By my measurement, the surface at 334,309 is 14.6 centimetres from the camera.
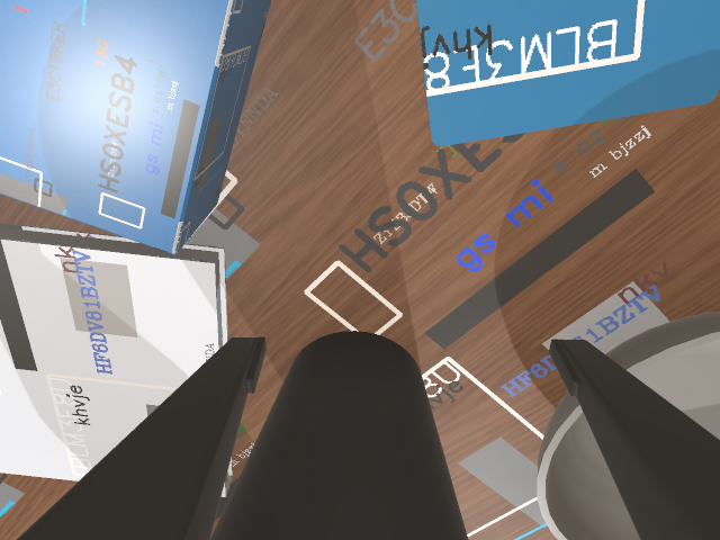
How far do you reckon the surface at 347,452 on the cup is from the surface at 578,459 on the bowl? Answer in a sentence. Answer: It comes to 9.6 centimetres.
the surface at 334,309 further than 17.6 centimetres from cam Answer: Nope
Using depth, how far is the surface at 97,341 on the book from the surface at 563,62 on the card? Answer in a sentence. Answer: I get 14.3 centimetres.
